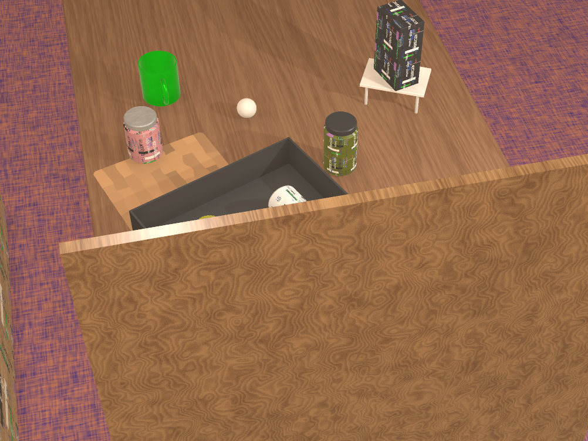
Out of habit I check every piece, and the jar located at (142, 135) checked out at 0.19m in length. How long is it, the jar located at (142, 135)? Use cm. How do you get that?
Actual span ≈ 19.0 cm (given)
There's nothing to calculate: the length is 19.0 cm.
